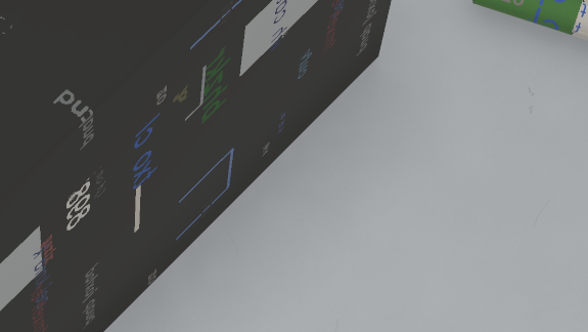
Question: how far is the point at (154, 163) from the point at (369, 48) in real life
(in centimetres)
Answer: 12.3 centimetres

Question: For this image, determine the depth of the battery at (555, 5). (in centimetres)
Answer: 73.2 centimetres

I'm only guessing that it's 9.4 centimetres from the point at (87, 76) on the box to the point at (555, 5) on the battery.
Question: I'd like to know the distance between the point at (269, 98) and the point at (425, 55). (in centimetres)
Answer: 8.7 centimetres

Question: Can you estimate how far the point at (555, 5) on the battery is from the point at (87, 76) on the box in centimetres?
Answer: 22.2 centimetres

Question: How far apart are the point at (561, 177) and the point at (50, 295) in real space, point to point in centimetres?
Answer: 18 centimetres

